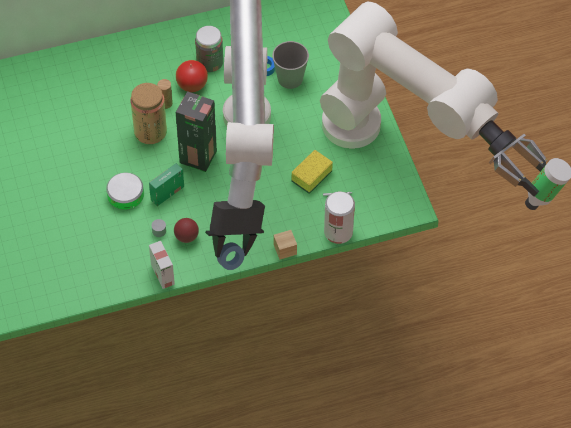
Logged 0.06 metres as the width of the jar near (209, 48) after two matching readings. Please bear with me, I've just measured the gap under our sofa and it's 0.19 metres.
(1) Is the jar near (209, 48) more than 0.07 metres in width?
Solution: no
